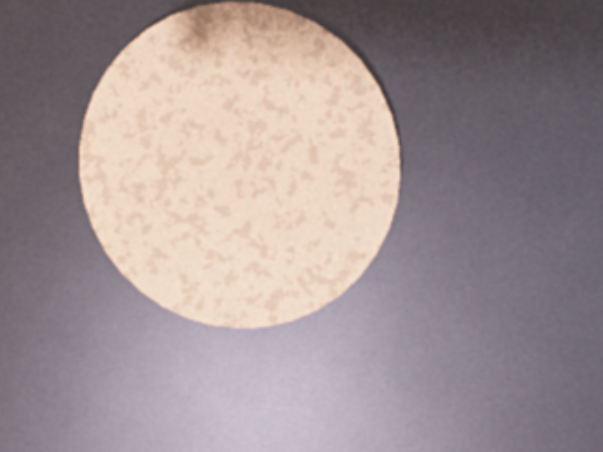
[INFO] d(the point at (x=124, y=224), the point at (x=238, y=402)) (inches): 2.7
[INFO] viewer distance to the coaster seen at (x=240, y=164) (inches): 6.6
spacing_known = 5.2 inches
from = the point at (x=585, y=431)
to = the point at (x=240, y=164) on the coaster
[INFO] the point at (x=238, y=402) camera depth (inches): 7.4
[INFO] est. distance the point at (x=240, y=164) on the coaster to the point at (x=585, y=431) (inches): 5.2
